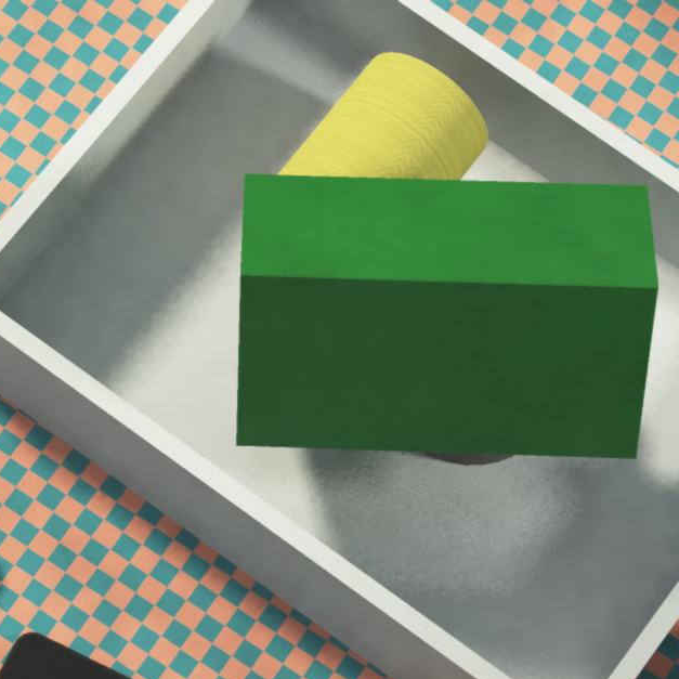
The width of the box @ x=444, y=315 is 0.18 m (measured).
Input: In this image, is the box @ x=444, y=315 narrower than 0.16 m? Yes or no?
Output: no
